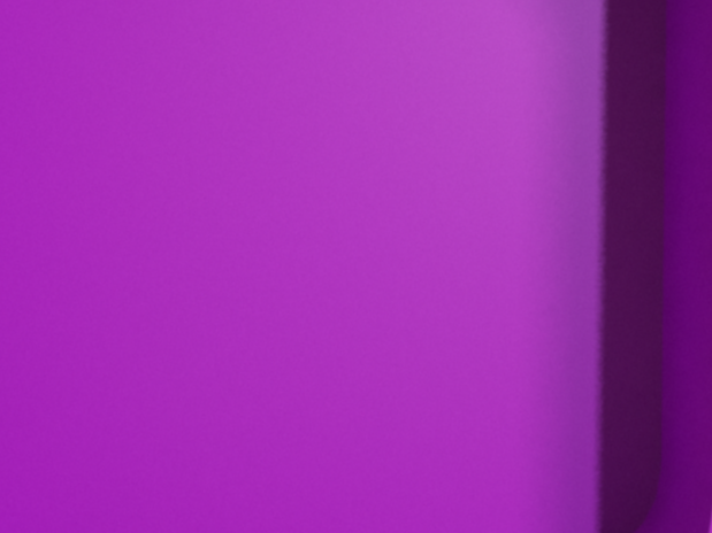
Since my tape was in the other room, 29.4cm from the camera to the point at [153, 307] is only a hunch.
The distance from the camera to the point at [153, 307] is 34.3cm.
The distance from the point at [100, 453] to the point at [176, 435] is 1.4cm.
